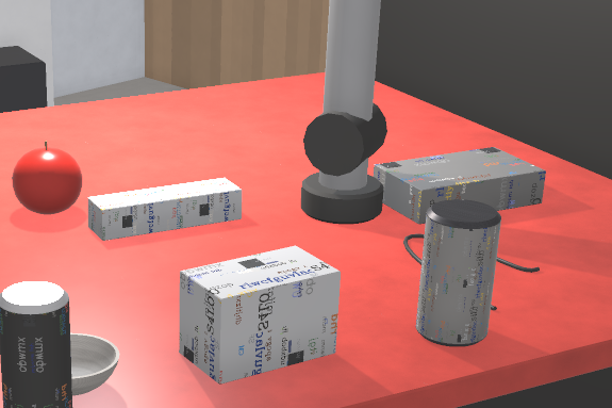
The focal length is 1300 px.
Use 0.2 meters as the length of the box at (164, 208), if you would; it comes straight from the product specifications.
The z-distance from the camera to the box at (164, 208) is 1.6 meters.
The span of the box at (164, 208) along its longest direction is 0.2 meters.
